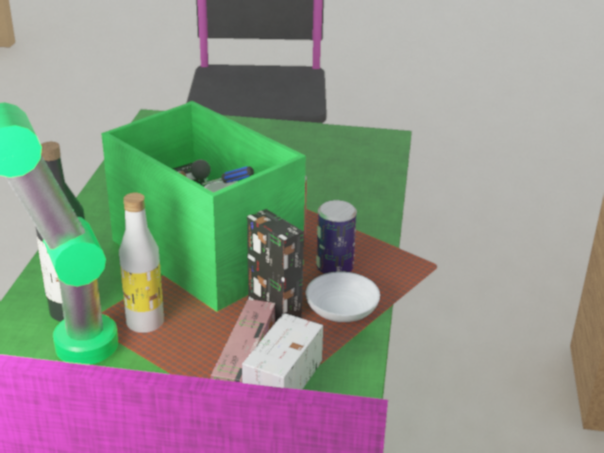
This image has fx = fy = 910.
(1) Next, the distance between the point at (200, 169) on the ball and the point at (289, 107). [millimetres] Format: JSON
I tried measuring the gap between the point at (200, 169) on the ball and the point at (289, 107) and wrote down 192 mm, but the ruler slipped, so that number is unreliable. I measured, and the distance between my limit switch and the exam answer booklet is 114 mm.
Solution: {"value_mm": 1253}
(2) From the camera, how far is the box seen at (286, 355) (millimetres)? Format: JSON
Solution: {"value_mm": 1297}
